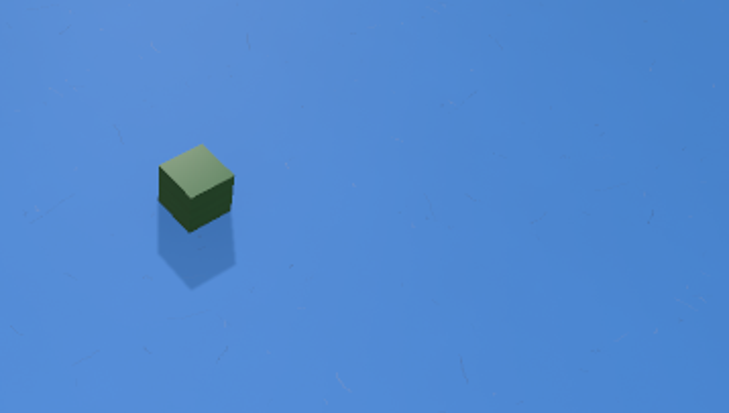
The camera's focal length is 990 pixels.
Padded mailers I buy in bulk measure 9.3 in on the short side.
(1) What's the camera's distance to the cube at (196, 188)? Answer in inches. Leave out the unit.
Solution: 13
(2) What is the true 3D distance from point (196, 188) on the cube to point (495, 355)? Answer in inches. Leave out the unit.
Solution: 4
